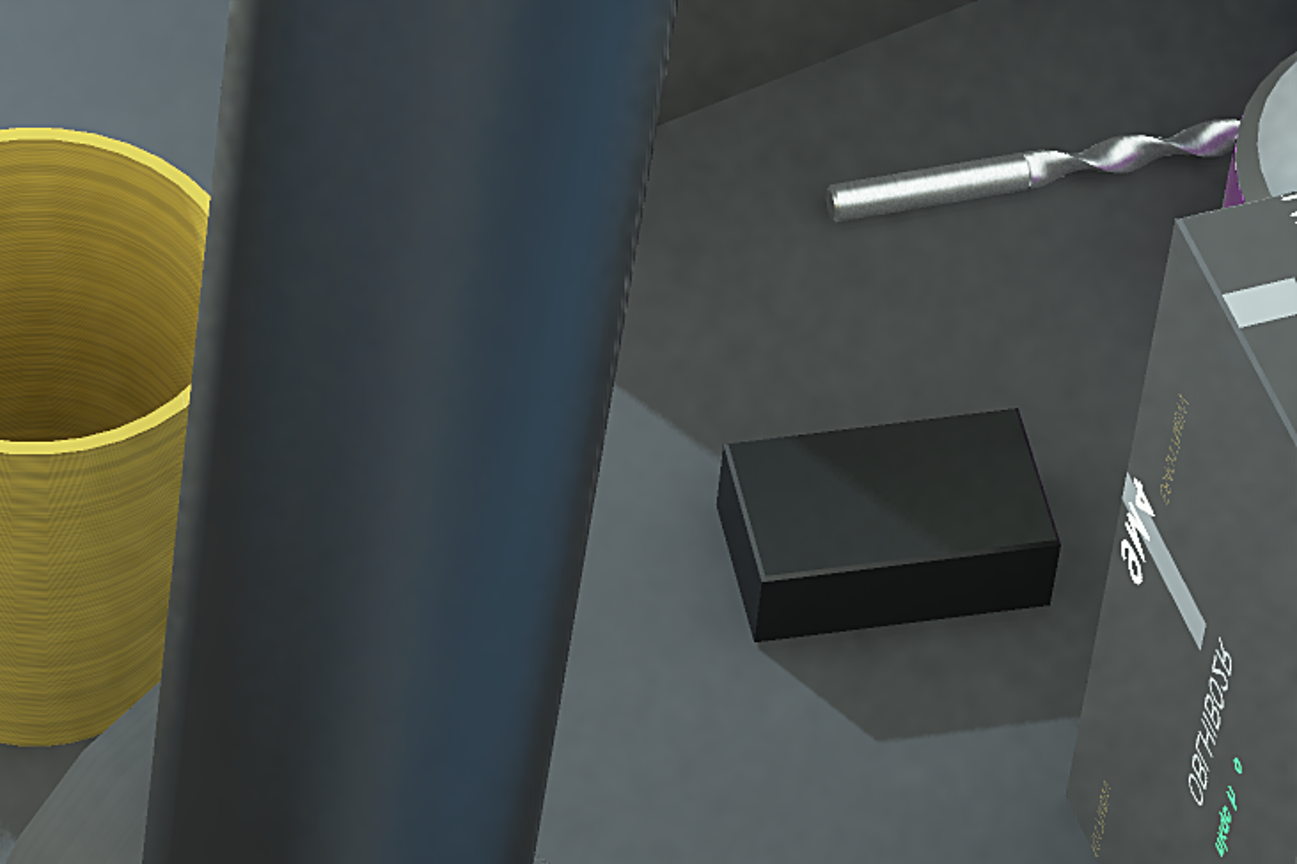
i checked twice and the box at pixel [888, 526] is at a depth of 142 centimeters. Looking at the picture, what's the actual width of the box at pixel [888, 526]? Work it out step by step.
Distance ~ 142.0 cm, as given
Edges: (876, 427), (901, 624)
Apparent size = sqrt((901 - 876)**2 + (624 - 427)**2) = 199 px
Focal length ~ 6990 px
Physical size = distance * apparent size / focal length = 142.0 * 199 / 6990 = 4.0 cm
